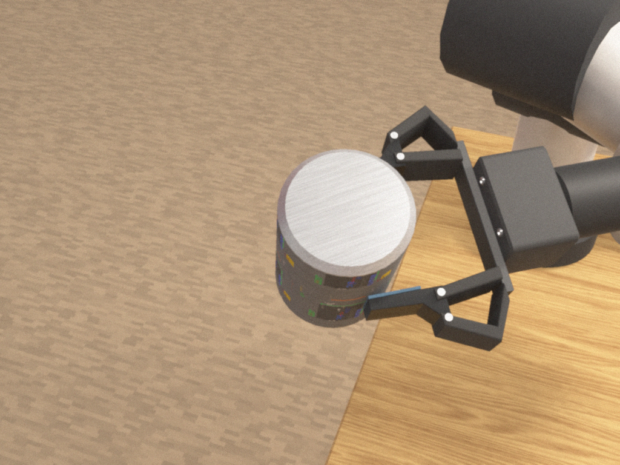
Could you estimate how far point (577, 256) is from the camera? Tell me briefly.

26.9 inches.

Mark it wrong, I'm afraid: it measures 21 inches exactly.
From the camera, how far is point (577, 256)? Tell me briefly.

It's 21 inches.

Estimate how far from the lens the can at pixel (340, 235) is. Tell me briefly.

The depth is 11.3 inches.

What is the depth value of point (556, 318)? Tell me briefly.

The camera is 19.6 inches from point (556, 318).

